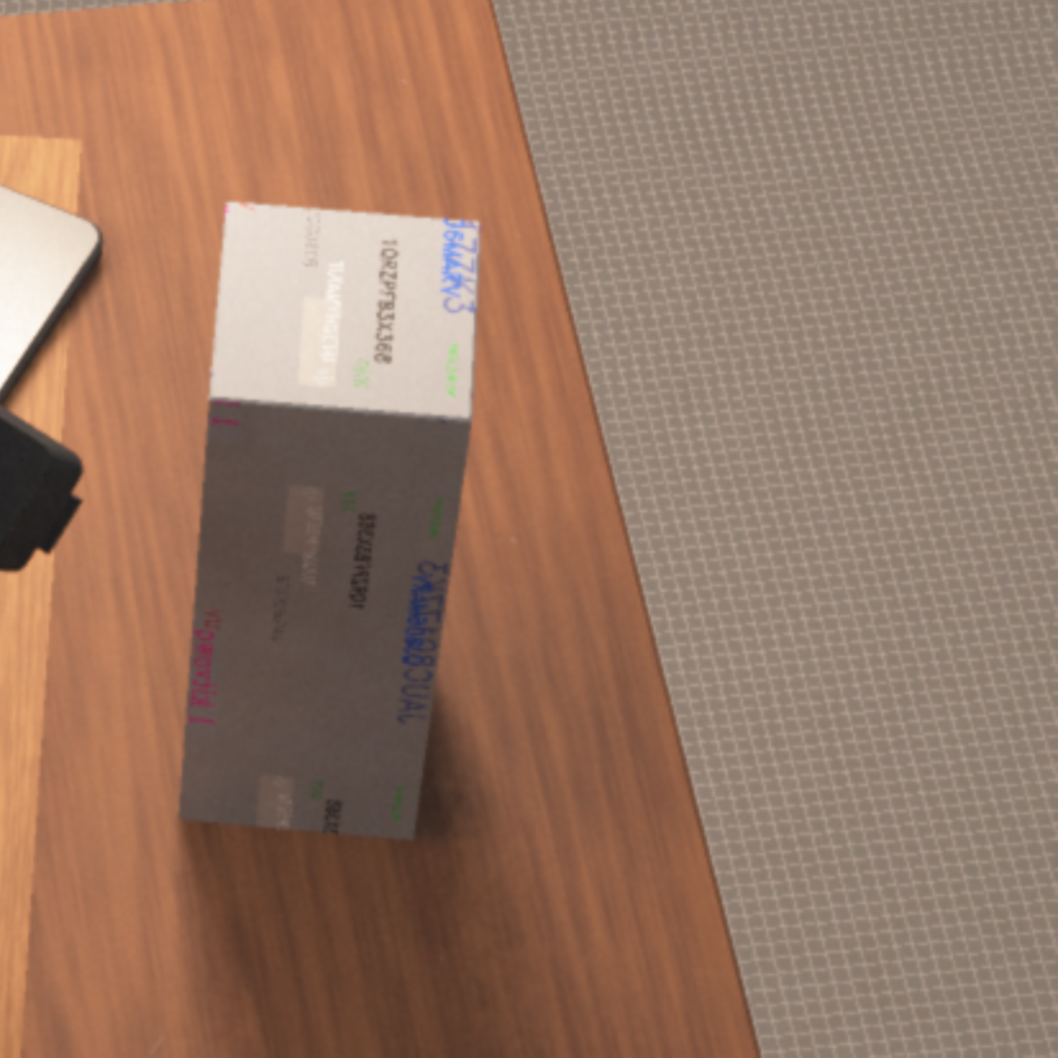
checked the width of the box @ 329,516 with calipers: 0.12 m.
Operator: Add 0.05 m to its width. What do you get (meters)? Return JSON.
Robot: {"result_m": 0.17}
